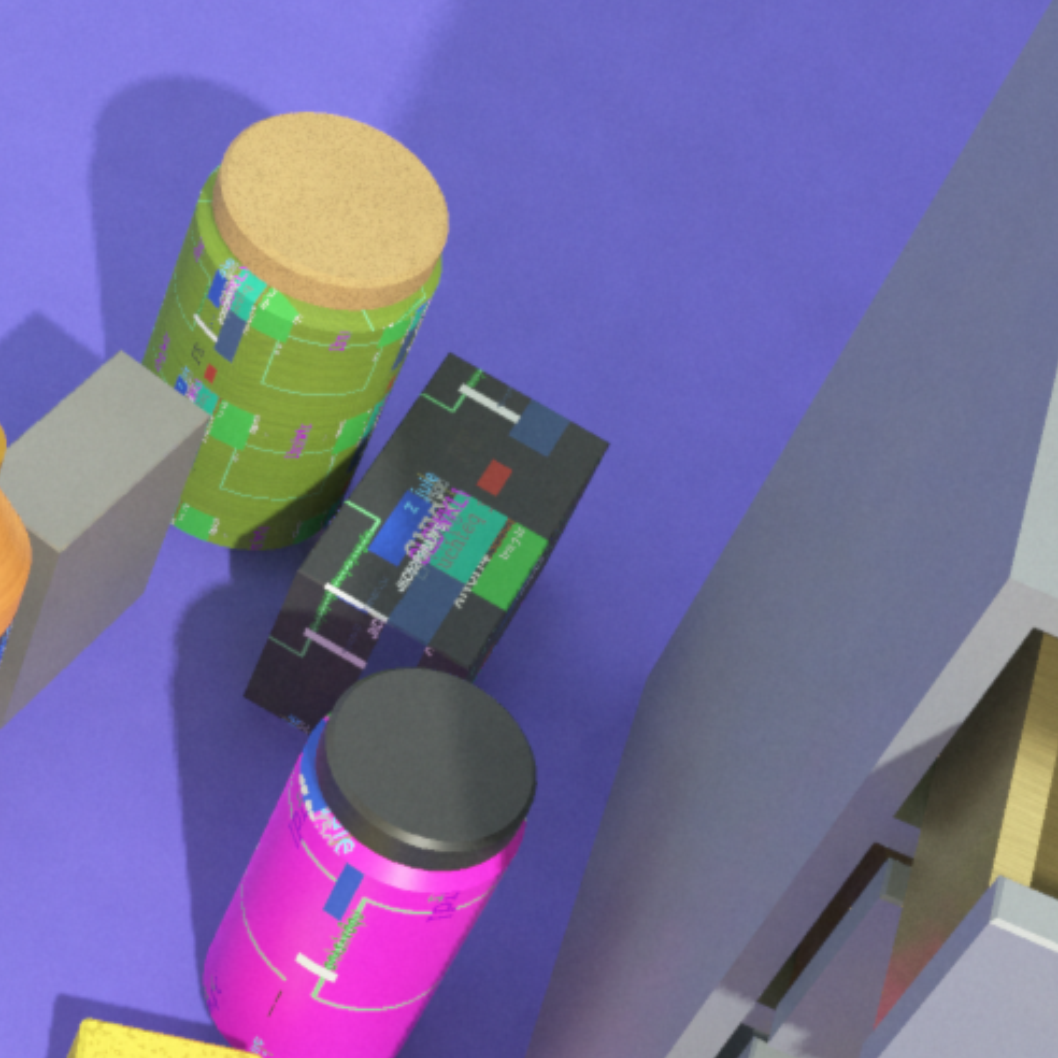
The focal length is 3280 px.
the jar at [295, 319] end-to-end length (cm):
16
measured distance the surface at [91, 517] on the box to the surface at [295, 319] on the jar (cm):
10
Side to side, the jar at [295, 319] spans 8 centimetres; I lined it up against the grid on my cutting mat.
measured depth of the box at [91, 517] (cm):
100
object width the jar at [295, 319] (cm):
8
